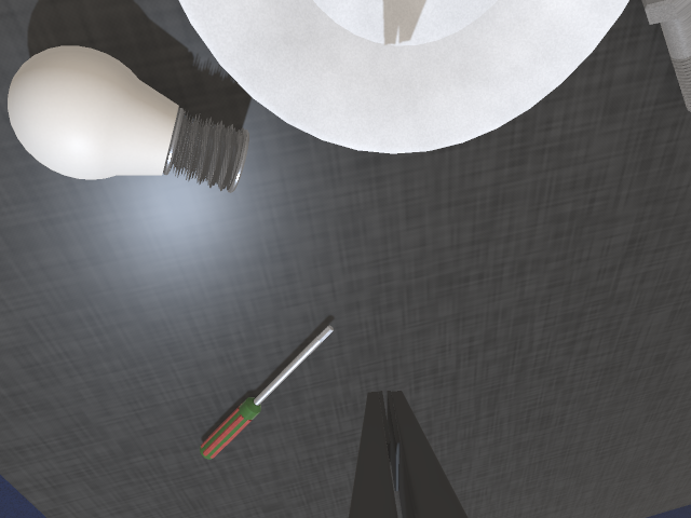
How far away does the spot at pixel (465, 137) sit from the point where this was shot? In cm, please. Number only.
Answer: 19.8
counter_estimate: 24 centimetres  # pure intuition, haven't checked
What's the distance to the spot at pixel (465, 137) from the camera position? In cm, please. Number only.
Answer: 19.8
